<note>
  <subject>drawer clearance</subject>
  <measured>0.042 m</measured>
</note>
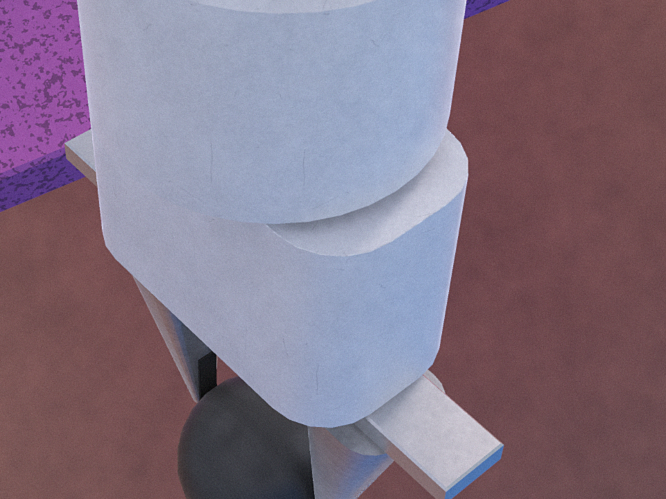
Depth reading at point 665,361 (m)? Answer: about 1.396 m
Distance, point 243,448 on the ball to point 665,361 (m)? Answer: about 1.116 m
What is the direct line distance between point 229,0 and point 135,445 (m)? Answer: about 1.209 m
